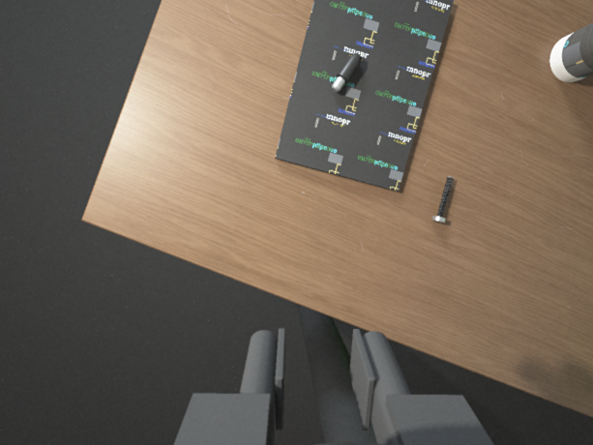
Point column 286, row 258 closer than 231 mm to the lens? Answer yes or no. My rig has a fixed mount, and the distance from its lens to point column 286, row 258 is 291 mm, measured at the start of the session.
no

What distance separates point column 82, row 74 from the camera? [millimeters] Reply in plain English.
That's 855 mm.

